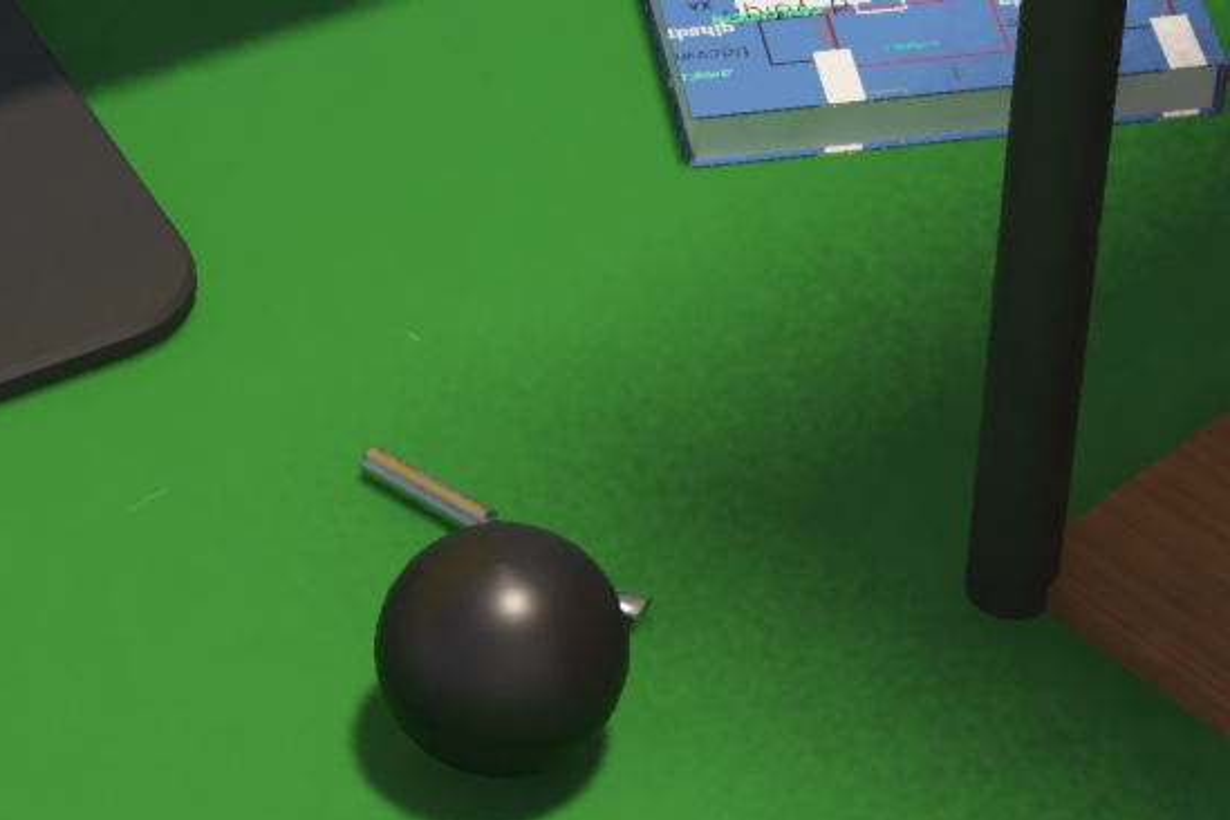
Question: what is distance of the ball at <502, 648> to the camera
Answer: 0.885 m

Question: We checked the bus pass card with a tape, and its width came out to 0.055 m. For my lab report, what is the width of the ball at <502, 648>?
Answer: 0.055 m

